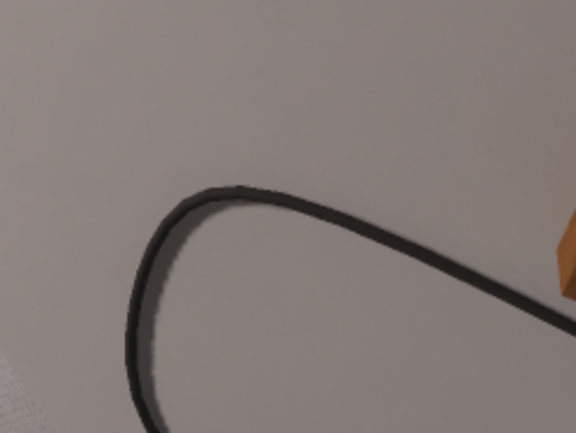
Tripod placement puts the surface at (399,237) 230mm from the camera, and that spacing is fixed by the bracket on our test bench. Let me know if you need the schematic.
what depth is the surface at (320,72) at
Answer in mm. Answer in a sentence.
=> That's 221mm.
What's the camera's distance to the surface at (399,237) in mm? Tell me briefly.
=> Depth: 230mm.
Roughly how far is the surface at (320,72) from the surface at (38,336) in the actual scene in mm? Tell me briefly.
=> 158mm
